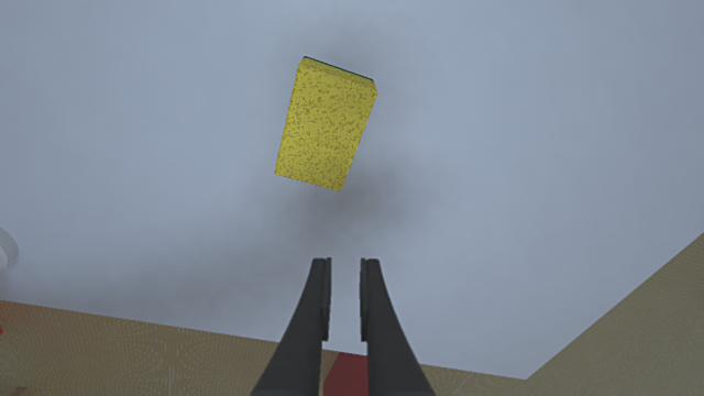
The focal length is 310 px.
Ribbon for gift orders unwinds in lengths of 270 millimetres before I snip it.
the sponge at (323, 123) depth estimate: 284 millimetres
